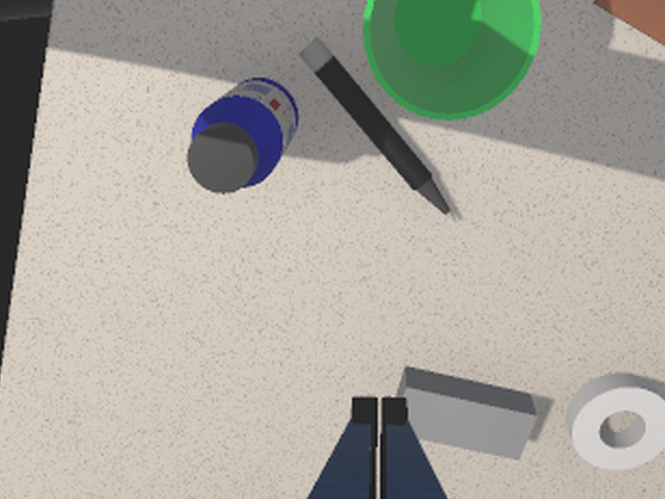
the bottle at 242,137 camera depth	12.4 inches
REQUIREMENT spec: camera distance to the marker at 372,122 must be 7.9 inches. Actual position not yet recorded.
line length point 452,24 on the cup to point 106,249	10.2 inches
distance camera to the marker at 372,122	15.9 inches
